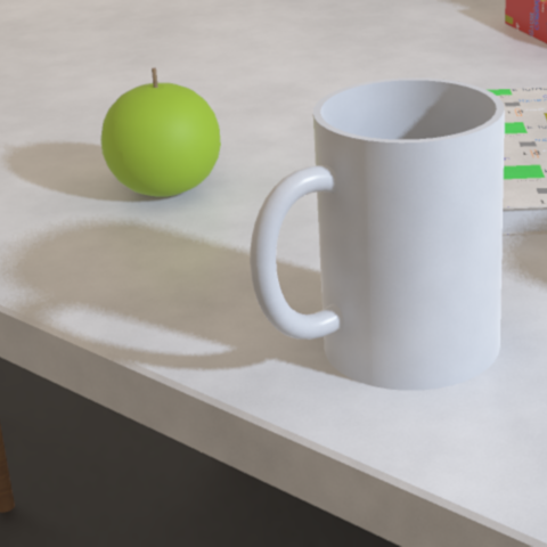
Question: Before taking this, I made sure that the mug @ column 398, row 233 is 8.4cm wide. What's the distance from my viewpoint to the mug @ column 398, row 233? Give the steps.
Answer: Actual size ≈ 8.4 cm (your figure)
Edge pixels: (253, 231), (502, 235)
Size in pixels = √((502 − 253)² + (235 − 231)²) = 249 px
Focal length ≈ 1340 px
Distance from the camera = focal length × actual size ÷ size in pixels = 1340 × 8.4 ÷ 249 = 45.2 cm
